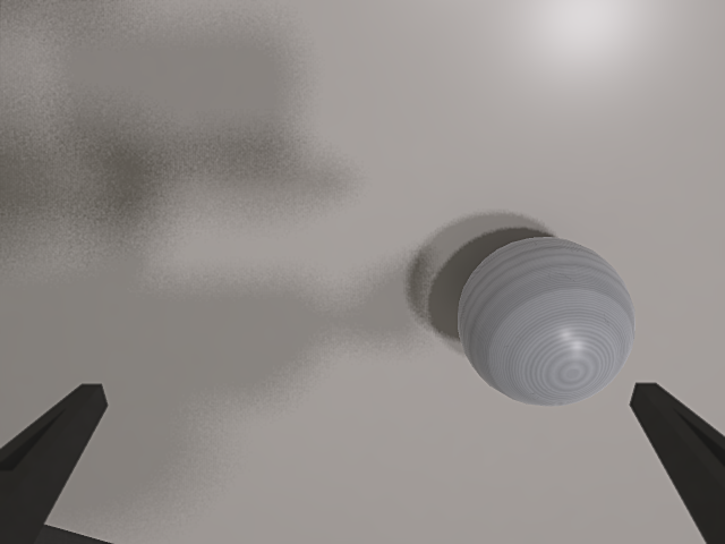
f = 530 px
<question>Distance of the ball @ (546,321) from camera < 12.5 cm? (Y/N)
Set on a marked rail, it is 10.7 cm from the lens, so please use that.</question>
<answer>Y</answer>
